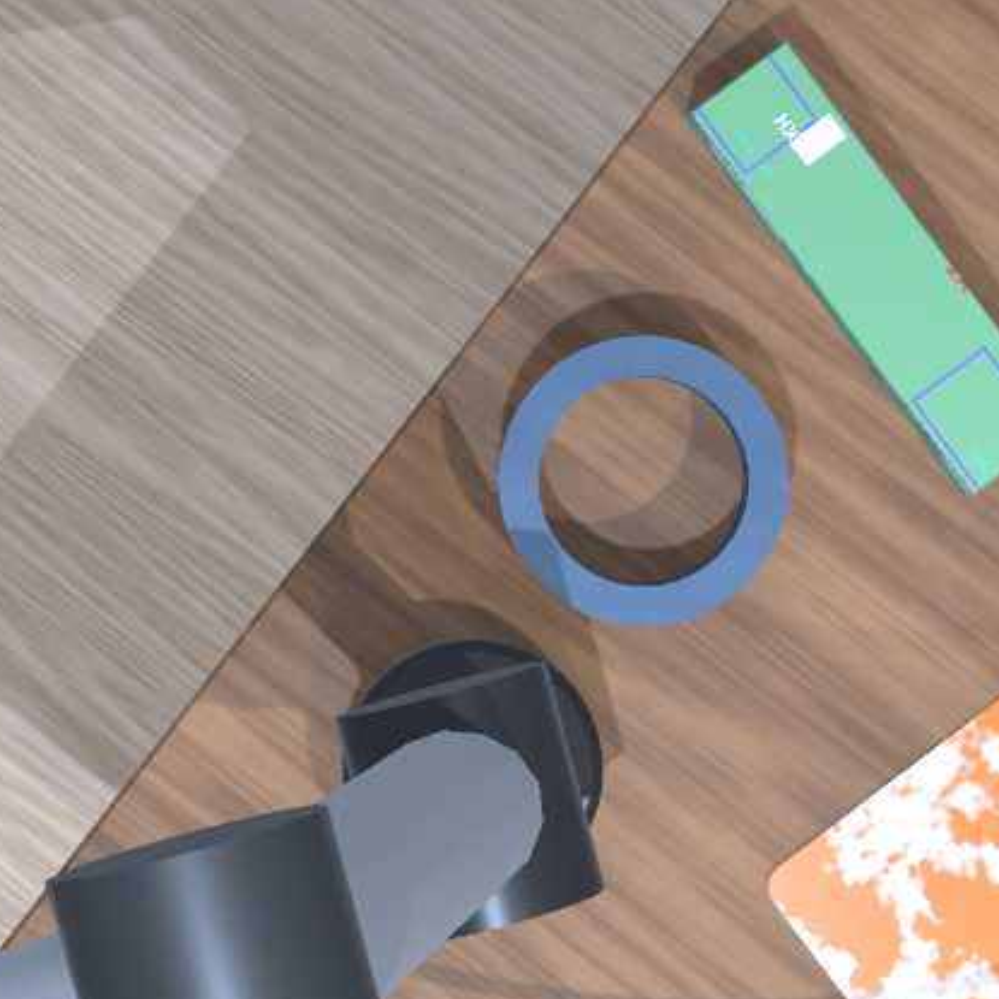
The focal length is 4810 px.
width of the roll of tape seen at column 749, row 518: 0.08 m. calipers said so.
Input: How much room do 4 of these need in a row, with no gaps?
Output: 0.32 m
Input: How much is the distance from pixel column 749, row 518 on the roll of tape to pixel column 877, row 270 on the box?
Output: 0.08 m
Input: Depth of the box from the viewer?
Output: 1.34 m
